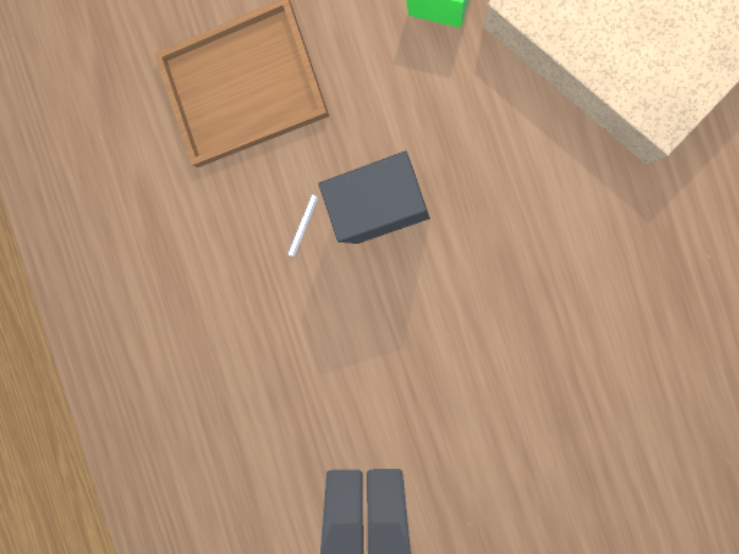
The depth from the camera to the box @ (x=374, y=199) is 354 millimetres.
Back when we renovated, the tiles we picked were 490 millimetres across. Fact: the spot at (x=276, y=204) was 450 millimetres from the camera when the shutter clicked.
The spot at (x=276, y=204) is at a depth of 450 millimetres.
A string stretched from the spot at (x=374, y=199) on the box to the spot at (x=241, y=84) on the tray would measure 182 millimetres.
